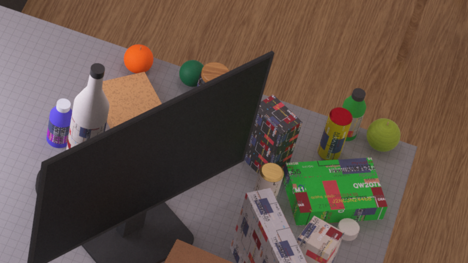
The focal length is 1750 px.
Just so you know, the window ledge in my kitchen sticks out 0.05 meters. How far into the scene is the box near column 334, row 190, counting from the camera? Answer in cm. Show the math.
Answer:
Real size: about 21.1 cm
Endpoints: (287, 194), (381, 187)
Size in pixels = sqrt((381 - 287)^2 + (194 - 187)^2) = 94 px
Distance from the camera = focal length * real size / size in pixels = 1750 * 21.1 / 94 = 392.8 cm
